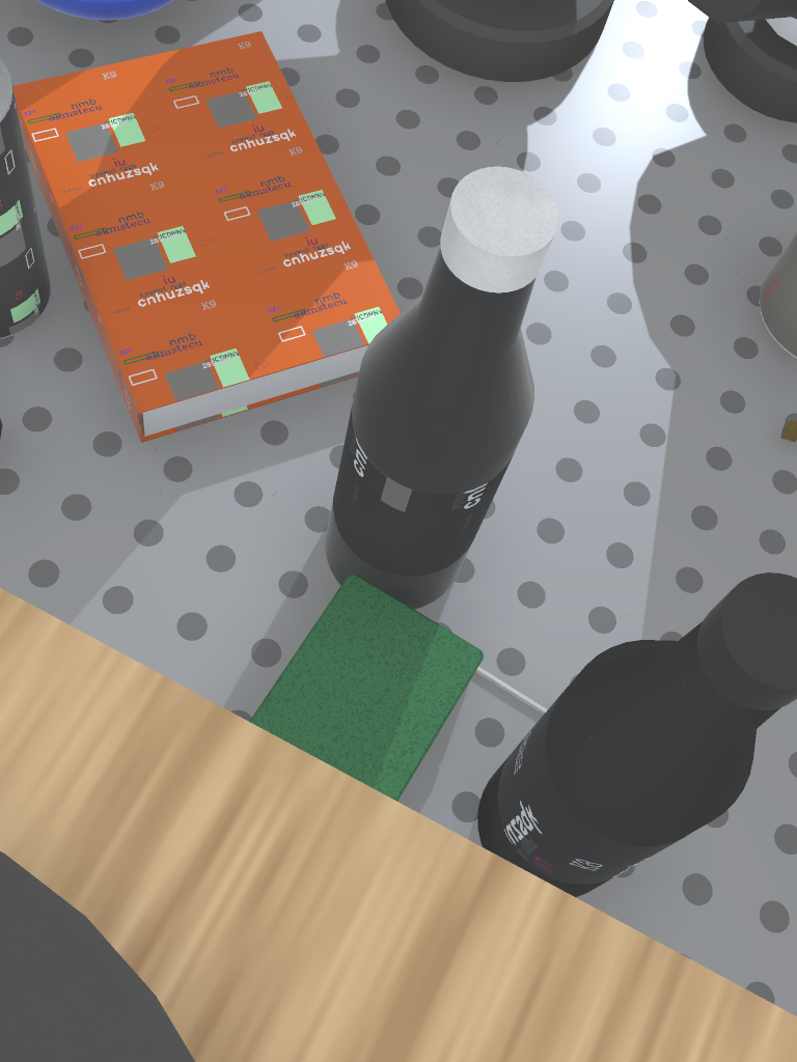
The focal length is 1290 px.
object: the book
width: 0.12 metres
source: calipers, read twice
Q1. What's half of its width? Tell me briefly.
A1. That comes to 0.06 metres.

